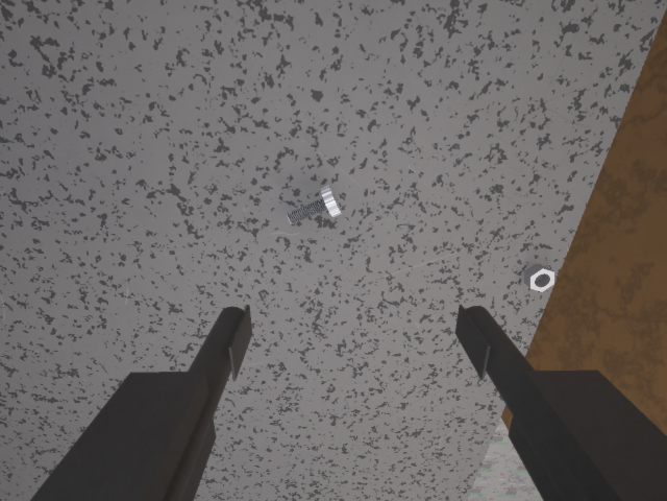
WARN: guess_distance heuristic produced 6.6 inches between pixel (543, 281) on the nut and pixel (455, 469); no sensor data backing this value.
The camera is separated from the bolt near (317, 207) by 8.2 inches.
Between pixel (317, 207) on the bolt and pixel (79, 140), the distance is 5.7 inches.
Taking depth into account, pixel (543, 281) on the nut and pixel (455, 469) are 8 inches apart.
